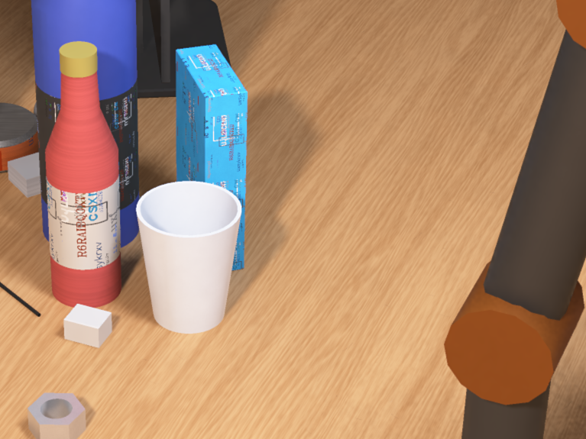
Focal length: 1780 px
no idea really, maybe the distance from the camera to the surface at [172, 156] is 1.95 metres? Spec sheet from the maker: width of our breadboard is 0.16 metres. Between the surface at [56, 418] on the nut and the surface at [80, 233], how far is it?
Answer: It's about 0.17 metres.
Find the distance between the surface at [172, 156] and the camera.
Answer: About 1.72 metres from the camera.
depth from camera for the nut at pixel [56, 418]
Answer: 1.38 metres or so.
